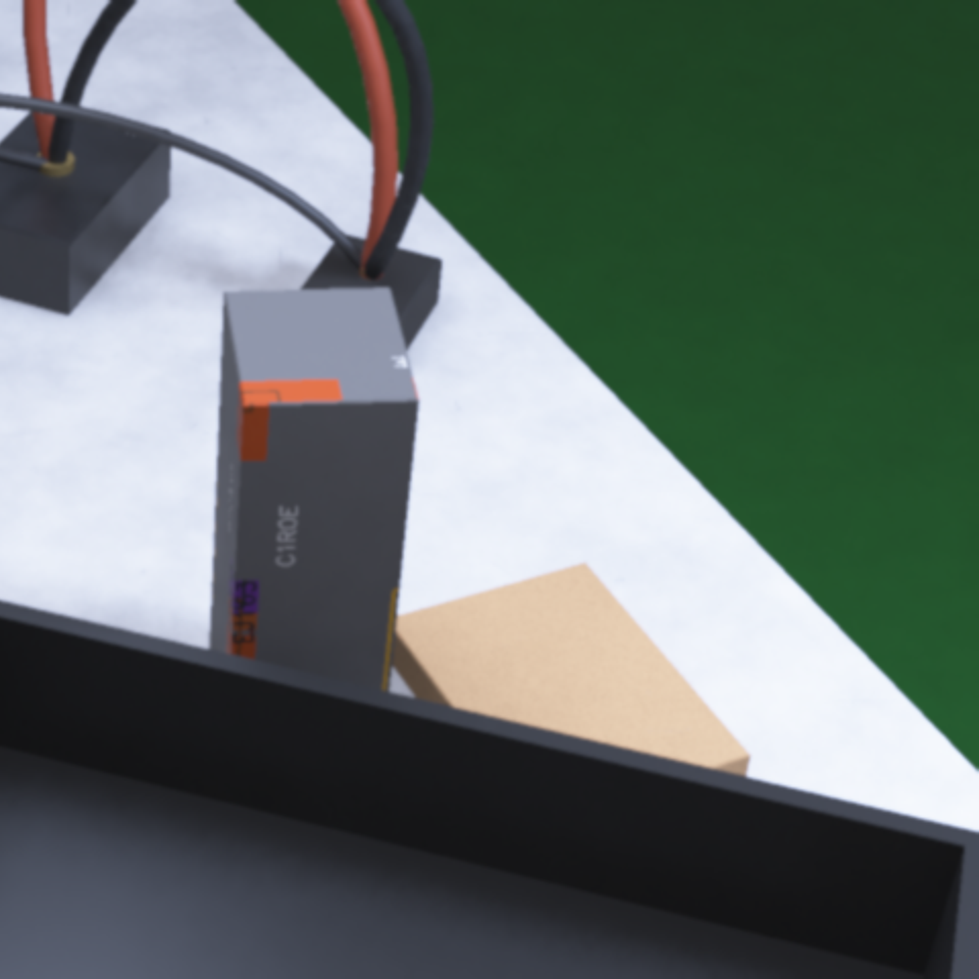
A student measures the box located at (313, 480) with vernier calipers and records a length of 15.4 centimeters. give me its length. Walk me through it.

True size ≈ 15.4 cm (your figure)
No estimate is needed, so the answer is 15.4 cm.
